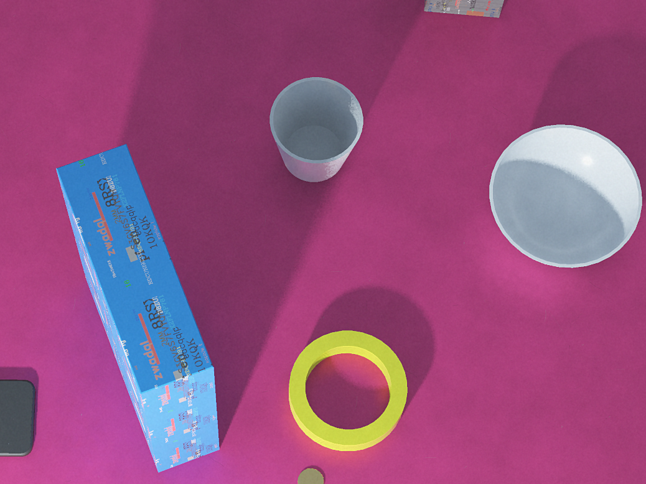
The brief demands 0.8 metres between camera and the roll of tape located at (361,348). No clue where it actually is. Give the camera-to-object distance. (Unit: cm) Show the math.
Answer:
True size ≈ 10.3 cm
Opposite edges: (289, 390), (406, 390)
Size in the image = 406 − 289 = 117 px
Focal length ≈ 1840 px
Depth = focal length × true size ÷ size in the image = 1840 × 10.3 ÷ 117 = 162.0 cm
